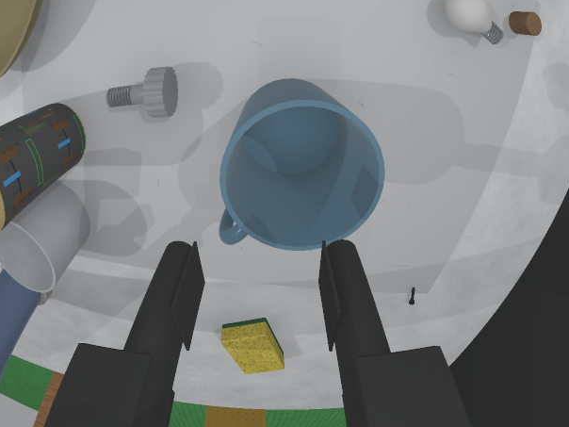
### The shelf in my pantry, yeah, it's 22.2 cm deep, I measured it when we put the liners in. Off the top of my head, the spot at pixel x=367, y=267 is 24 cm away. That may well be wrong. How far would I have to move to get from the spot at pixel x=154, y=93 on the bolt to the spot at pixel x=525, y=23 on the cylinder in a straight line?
31.3 cm

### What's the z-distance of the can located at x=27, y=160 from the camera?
14.6 cm

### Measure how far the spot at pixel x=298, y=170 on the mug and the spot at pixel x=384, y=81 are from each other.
10.6 cm

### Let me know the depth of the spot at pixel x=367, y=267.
31.8 cm

